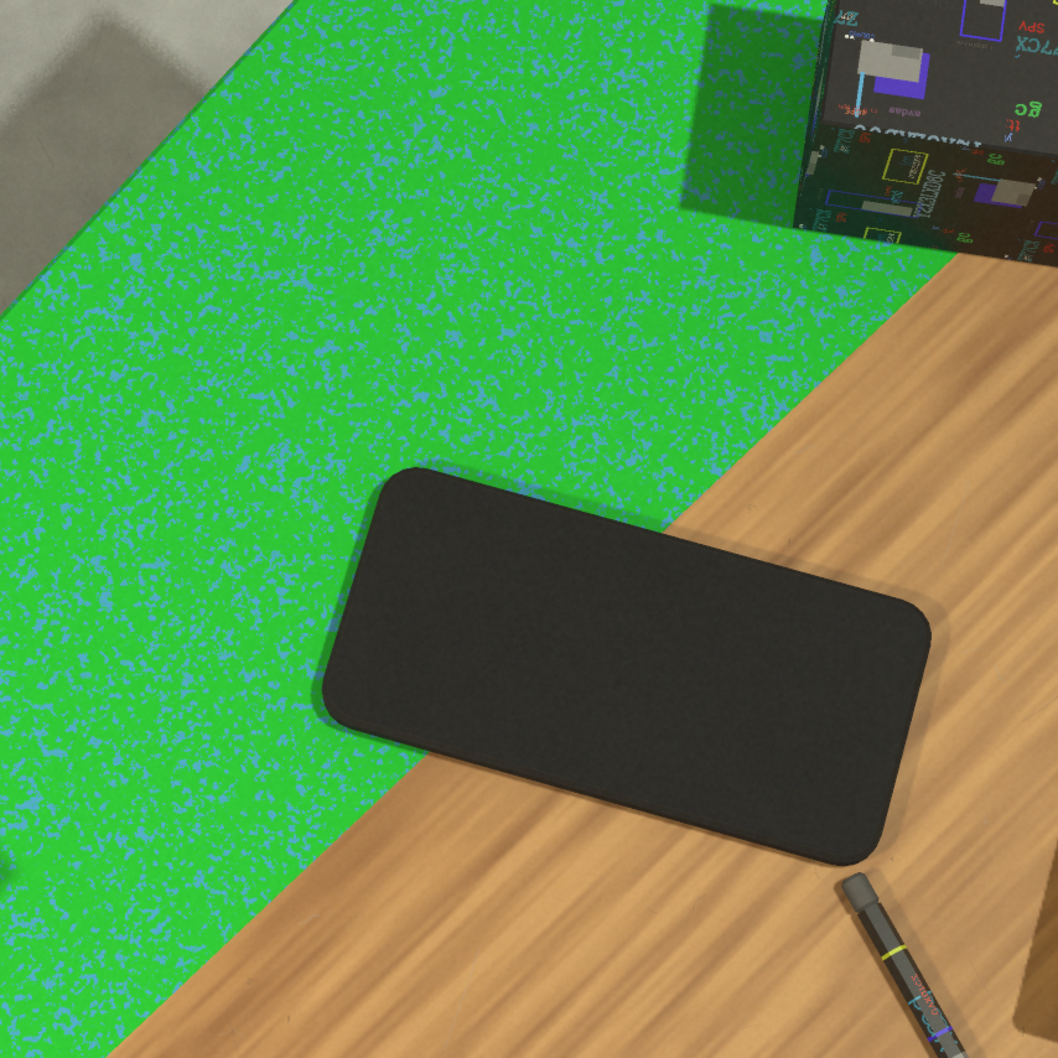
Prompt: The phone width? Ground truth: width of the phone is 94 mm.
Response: The stated value is 94 mm.

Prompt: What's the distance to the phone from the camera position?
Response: It's 1192 mm away.

